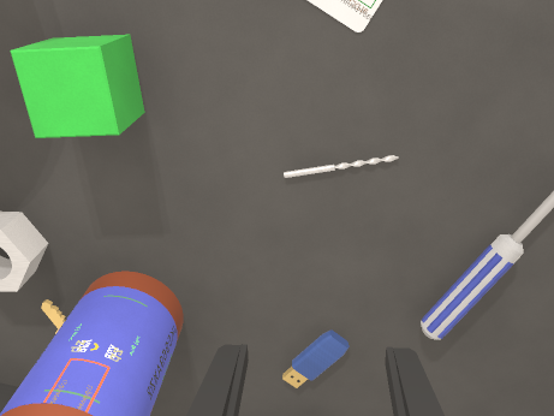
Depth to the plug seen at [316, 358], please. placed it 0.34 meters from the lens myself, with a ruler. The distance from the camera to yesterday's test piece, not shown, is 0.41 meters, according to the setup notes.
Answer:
0.34 meters
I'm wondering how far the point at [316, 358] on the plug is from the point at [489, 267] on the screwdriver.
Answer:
0.13 meters
